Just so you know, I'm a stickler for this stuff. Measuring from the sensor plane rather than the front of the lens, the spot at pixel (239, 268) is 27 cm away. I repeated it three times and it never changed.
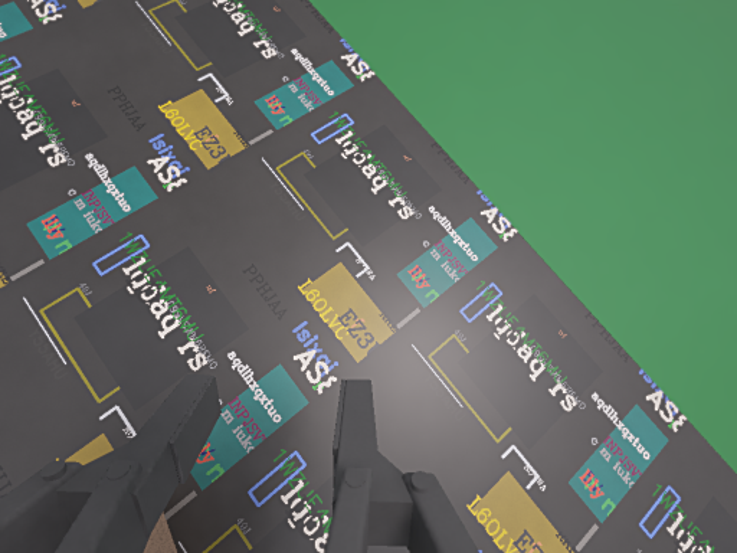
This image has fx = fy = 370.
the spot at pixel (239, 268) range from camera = 27 cm
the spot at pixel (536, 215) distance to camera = 102.3 cm
